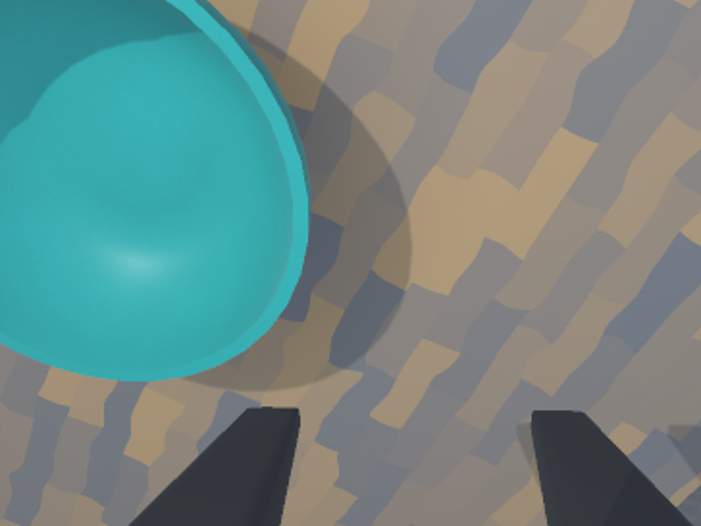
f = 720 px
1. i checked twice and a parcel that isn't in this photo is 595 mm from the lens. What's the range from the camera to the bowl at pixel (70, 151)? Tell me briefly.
The camera is 172 mm from the bowl at pixel (70, 151).
